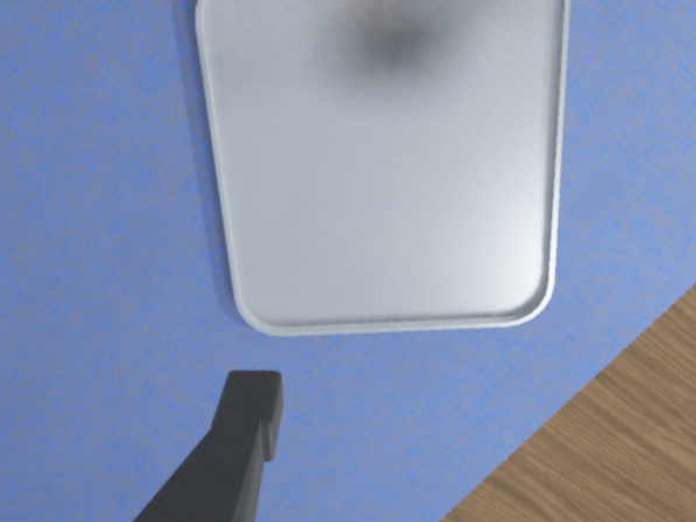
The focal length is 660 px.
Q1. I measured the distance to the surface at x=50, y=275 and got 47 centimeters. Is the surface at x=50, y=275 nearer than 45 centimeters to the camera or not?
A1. no

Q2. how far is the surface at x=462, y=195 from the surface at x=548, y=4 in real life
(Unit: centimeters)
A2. Measured point to point, the surface at x=548, y=4 and the surface at x=462, y=195 are 12.4 centimeters apart.

